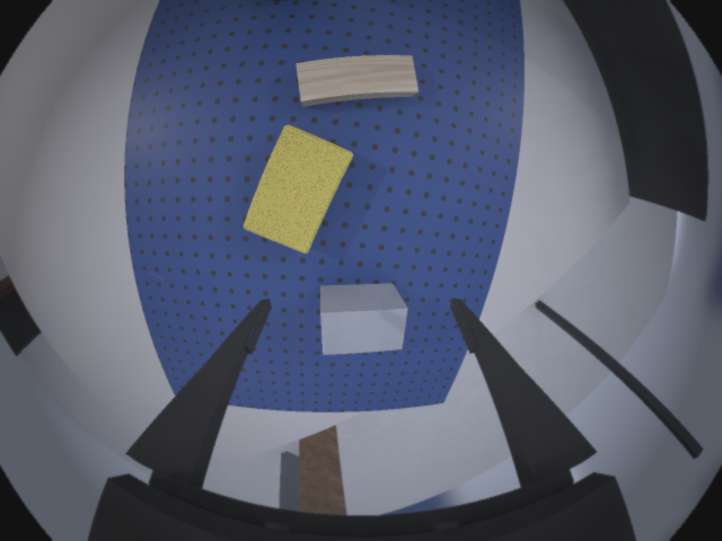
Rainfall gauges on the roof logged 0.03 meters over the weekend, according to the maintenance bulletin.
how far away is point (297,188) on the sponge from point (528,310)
Around 1.819 meters.
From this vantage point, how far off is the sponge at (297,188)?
Around 0.177 meters.
